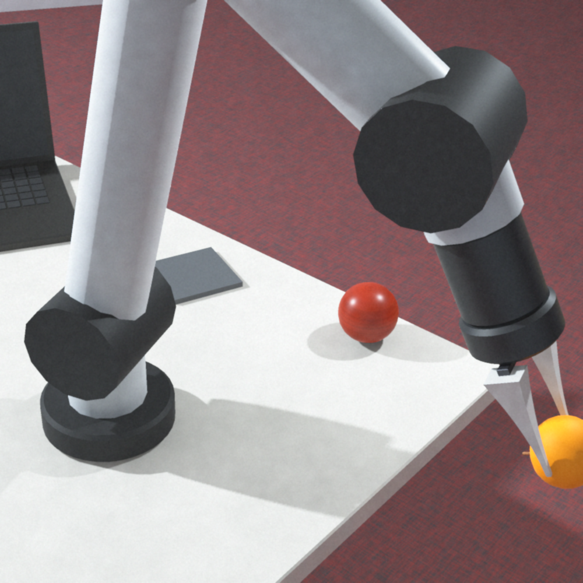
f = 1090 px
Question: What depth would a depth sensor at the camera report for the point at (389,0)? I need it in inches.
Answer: 185.4 inches

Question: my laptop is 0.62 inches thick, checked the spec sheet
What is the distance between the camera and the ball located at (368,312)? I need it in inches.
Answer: 47.1 inches

